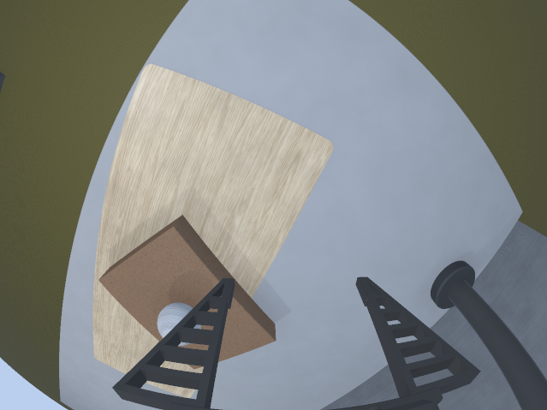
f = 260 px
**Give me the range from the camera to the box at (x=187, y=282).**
The camera depth at the box at (x=187, y=282) is 11.5 inches.

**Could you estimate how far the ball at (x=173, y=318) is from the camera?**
The ball at (x=173, y=318) has a depth from the camera of 10.2 inches.

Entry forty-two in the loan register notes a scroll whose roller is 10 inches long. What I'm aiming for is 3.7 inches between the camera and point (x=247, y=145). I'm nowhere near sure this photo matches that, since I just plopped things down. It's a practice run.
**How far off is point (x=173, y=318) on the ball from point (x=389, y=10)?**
Measured point to point, point (x=173, y=318) on the ball and point (x=389, y=10) are 50.8 inches apart.

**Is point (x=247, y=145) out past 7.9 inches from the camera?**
Yes

